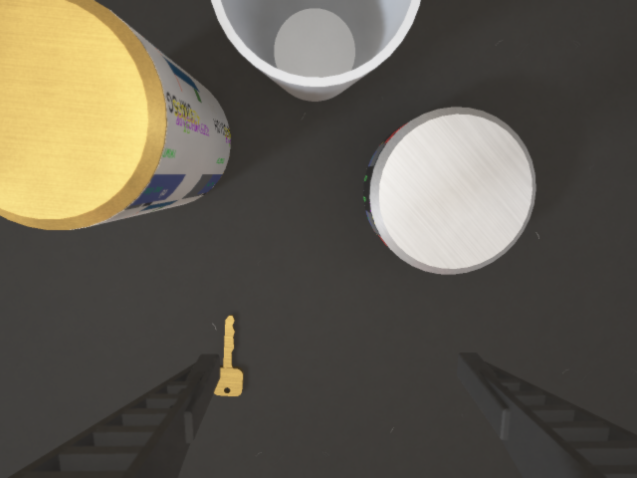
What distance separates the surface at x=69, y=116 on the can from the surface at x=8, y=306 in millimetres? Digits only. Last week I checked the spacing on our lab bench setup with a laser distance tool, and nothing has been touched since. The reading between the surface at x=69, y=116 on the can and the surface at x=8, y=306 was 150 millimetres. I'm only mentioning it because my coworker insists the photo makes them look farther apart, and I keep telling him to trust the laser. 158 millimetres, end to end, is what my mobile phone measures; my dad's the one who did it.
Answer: 150
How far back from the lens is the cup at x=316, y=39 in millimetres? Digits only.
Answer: 180
